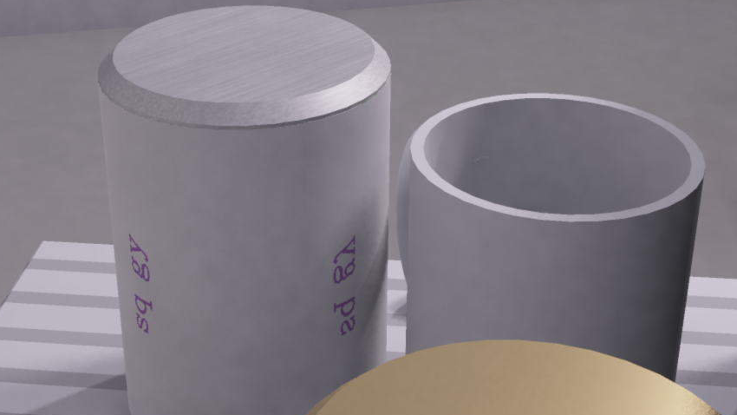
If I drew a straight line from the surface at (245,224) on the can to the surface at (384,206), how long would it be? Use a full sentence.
As the crow flies, the surface at (245,224) on the can to the surface at (384,206) is 44 mm.

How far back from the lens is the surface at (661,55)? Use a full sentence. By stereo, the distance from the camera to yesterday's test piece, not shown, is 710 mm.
The depth of the surface at (661,55) is 3080 mm.

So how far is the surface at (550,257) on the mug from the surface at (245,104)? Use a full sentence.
The direct distance between the surface at (550,257) on the mug and the surface at (245,104) works out to 77 mm.

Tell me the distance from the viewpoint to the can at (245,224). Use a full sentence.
Along the camera's viewing axis, the can at (245,224) is 305 mm out.

